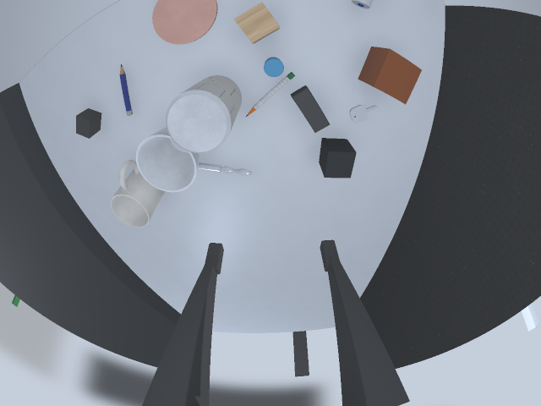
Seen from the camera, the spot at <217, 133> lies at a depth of 21.2cm.
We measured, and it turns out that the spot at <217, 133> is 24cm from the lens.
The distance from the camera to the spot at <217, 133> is 24cm.
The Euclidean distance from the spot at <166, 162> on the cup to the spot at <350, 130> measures 34cm.
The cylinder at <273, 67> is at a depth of 25.7cm.
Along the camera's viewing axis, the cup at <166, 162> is 35.1cm out.
